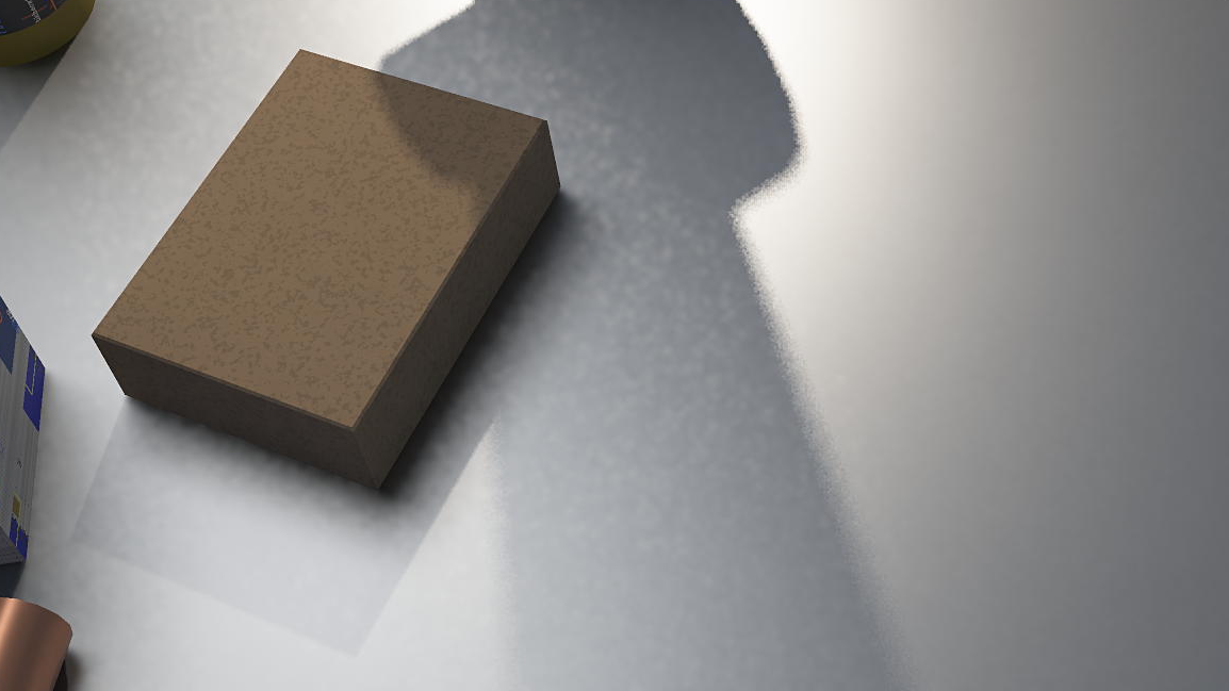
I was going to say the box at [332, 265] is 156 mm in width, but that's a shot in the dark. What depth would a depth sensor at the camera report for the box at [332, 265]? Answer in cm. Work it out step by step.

Physical size ≈ 9.5 cm
Edges: (205, 179), (469, 338)
Size in the image = √((469 − 205)² + (338 − 179)²) = 308 px
Focal length ≈ 1920 px
Depth = focal length × physical size ÷ size in the image = 1920 × 9.5 ÷ 308 = 59.2 cm
